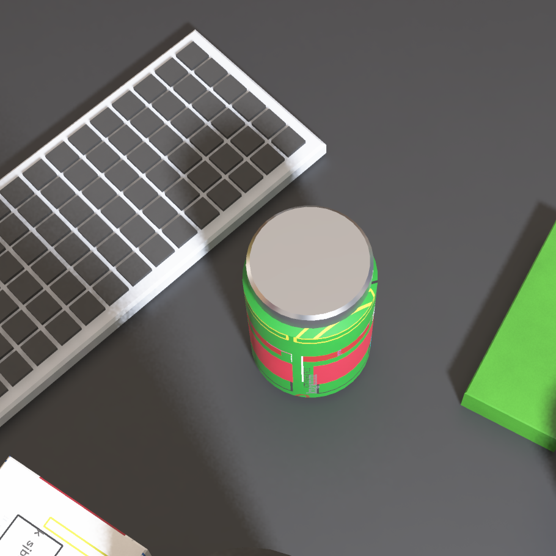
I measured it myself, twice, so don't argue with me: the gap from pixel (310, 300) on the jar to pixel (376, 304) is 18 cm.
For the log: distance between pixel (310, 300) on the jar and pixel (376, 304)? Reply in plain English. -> 18 cm
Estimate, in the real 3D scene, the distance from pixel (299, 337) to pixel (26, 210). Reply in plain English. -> Straight line: 30.4 cm.
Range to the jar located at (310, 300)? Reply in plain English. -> 81.8 cm.
